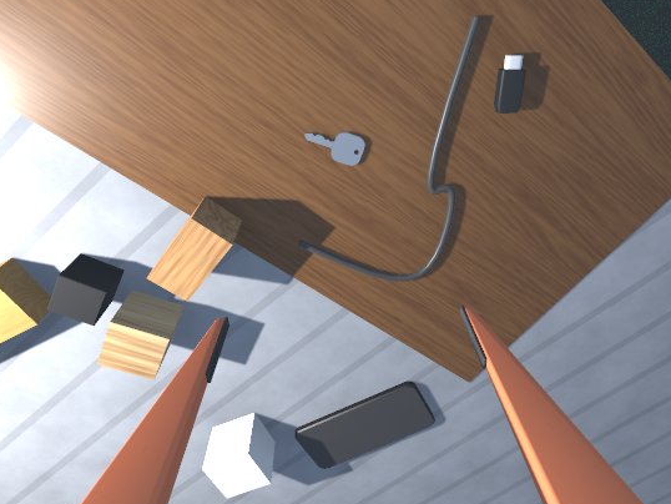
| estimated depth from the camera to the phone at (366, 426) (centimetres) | 49.7 |
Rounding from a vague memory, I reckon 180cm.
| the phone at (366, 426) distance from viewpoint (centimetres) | 49.7 |
